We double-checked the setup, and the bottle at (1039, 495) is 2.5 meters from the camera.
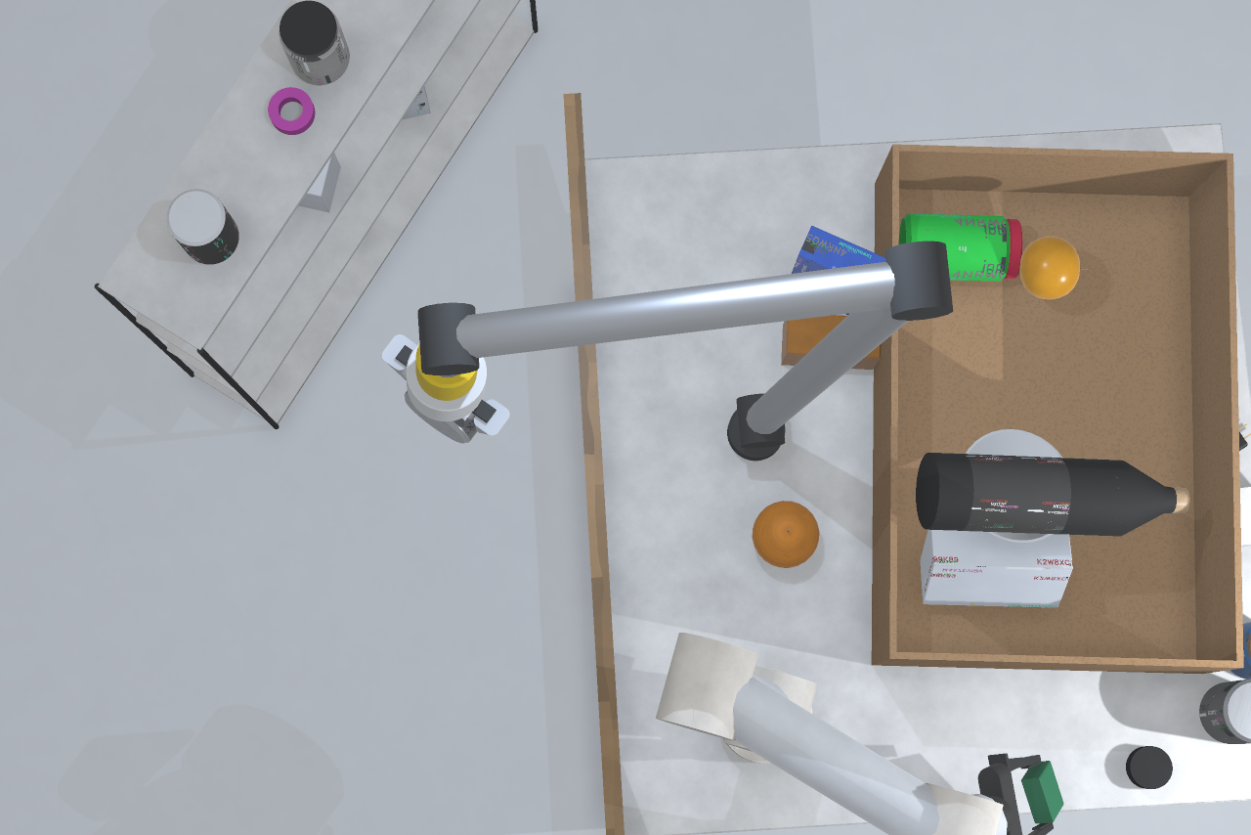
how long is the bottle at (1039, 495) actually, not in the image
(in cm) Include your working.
Depth ~ 250.0 cm, as given
Edges: (916, 490), (1188, 501)
Apparent span = sqrt((1188 - 916)**2 + (501 - 490)**2) = 272 px
Focal length ~ 2140 px
Physical span = depth * apparent span / focal length = 250.0 * 272 / 2140 = 31.8 cm
